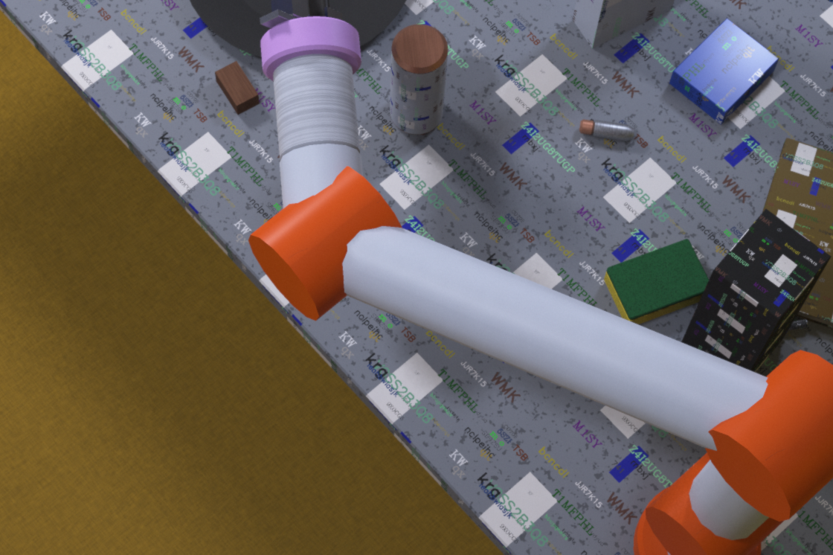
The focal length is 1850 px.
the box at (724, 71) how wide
0.3 feet
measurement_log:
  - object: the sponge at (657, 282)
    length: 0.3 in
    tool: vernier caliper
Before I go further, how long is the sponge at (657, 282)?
About 0.3 feet, going by the photo. Is 0.3 in a typo?
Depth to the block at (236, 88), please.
6 feet
